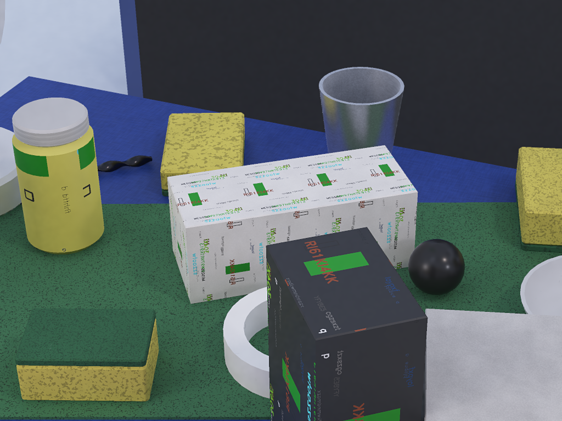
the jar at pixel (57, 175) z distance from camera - 90 centimeters.
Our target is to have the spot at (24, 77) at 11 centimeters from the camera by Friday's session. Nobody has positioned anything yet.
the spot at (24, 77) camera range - 325 centimeters.
